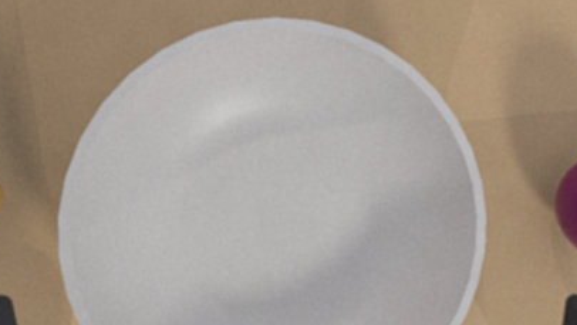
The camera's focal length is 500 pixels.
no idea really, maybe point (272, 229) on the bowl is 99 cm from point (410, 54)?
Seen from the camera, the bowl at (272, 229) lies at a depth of 17 cm.
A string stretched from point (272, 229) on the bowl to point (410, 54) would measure 8 cm.
